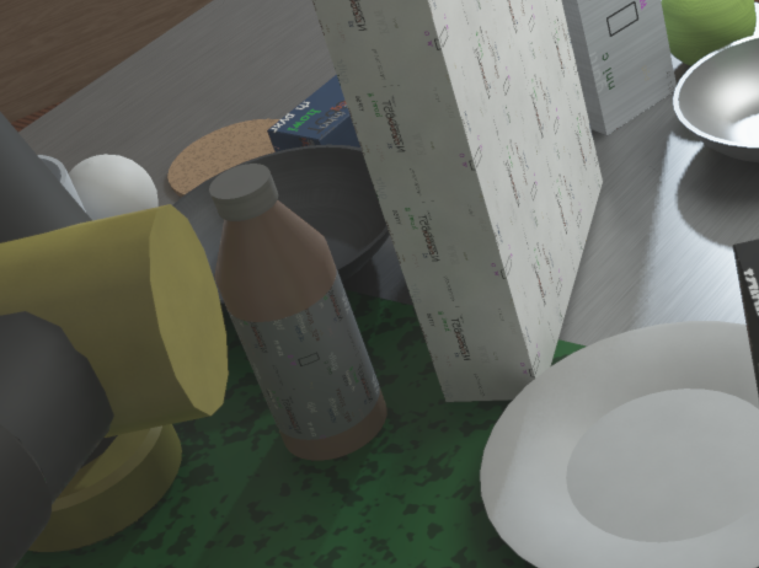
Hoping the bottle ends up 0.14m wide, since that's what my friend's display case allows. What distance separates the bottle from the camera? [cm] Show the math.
Real size ≈ 5.6 cm
Edges: (238, 332), (342, 289)
Apparent size = √((342 − 238)² + (332 − 289)²) = 113 px
Focal length ≈ 1550 px
Distance from the camera = focal length × real size / apparent size = 1550 × 5.6 / 113 = 76.8 cm
